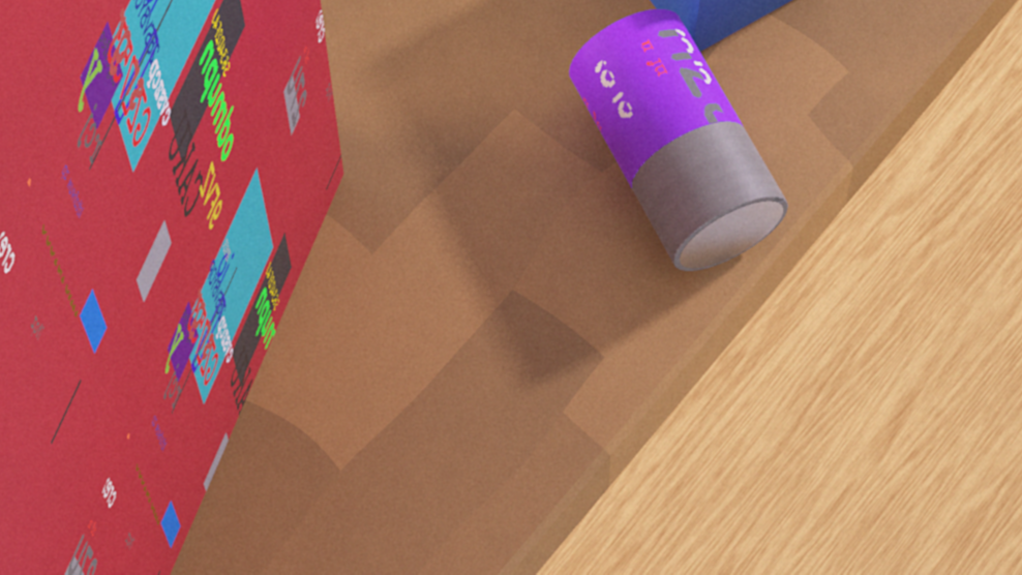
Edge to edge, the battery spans 3.2 centimetres.
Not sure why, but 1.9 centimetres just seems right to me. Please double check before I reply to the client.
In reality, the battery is 3.2 centimetres wide.
